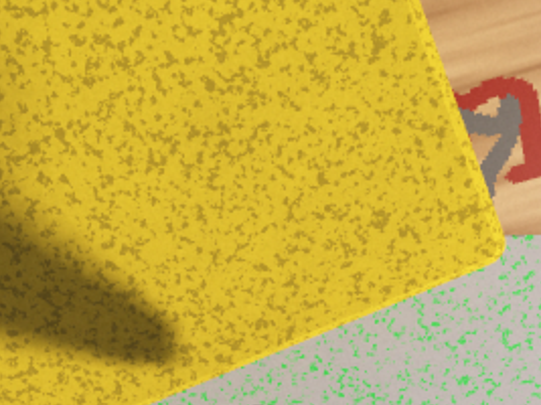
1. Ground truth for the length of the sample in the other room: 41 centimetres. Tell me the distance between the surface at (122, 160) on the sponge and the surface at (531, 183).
8.3 centimetres
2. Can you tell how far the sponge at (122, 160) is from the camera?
11.5 centimetres
